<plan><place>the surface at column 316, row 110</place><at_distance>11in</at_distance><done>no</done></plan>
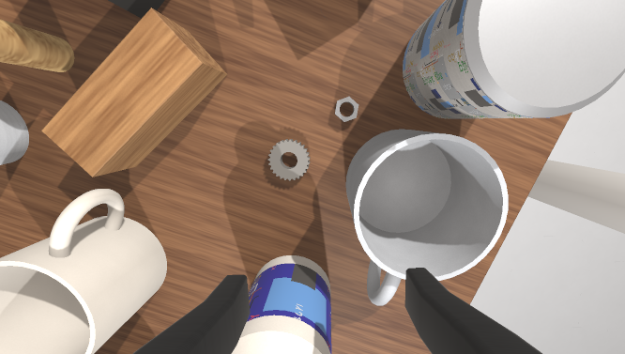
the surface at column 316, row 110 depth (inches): 9.2
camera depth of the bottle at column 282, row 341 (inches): 6.3
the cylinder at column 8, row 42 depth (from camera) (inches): 7.5
